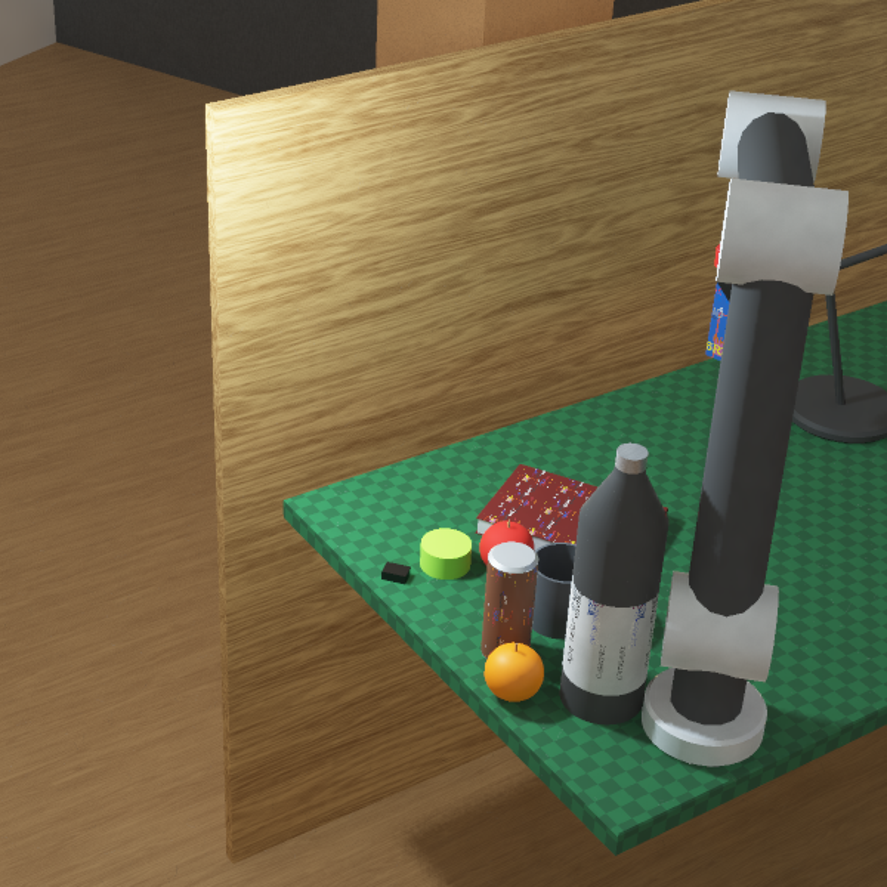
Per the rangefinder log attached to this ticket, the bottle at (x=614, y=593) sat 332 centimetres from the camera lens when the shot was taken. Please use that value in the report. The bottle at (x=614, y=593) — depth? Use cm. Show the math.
Depth = 332.0 cm (your figure)
So the depth is 332.0 cm.
